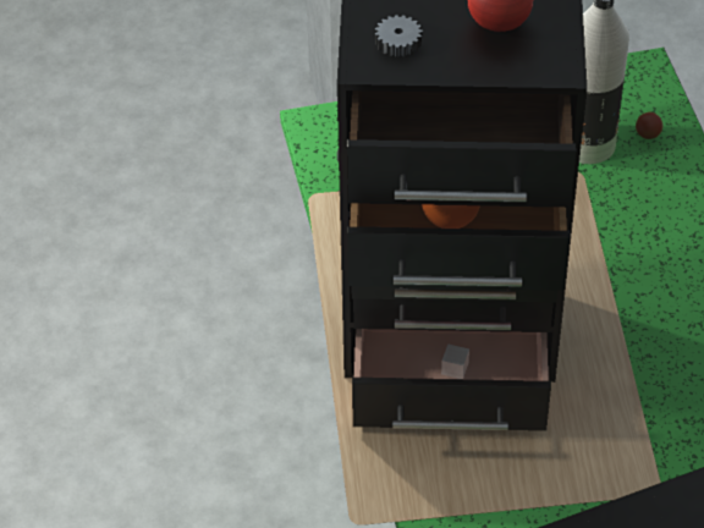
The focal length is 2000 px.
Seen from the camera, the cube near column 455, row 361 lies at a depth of 9.2 feet.
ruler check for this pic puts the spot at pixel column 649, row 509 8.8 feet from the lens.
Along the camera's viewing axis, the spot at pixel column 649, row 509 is 8.8 feet out.
